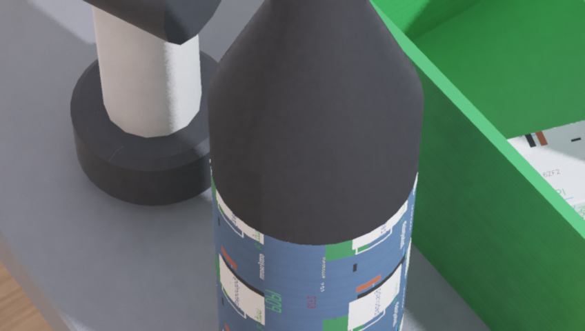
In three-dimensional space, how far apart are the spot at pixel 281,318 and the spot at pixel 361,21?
14.5 cm

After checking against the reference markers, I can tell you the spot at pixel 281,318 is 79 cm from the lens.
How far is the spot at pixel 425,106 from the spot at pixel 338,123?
15.9 cm

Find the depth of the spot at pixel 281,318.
79 cm

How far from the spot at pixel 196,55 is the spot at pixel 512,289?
18.6 cm

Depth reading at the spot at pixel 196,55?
90.6 cm

